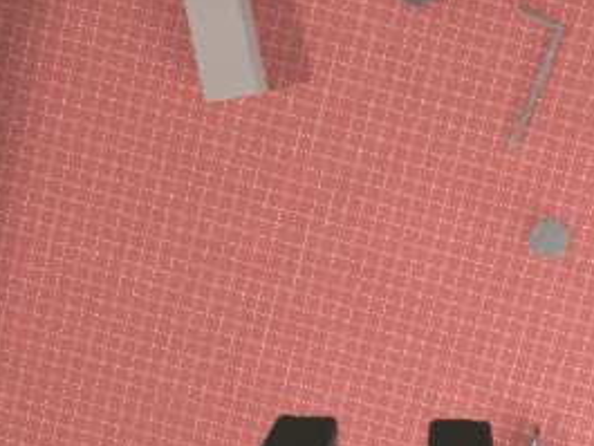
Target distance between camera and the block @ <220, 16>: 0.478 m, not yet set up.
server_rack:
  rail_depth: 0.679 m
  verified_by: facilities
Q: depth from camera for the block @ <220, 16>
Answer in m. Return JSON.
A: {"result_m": 0.386}
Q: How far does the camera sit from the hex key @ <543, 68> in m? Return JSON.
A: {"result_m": 0.363}
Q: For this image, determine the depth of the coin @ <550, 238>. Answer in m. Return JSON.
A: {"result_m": 0.383}
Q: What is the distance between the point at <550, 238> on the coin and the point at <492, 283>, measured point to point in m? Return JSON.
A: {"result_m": 0.042}
